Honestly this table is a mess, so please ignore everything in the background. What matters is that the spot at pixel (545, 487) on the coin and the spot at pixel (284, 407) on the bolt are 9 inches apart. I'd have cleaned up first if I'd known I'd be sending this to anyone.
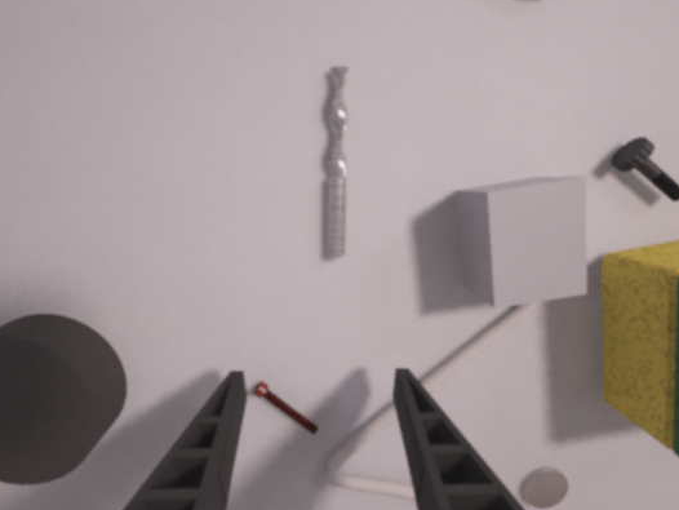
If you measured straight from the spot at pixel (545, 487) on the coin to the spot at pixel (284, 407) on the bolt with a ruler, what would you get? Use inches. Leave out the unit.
9
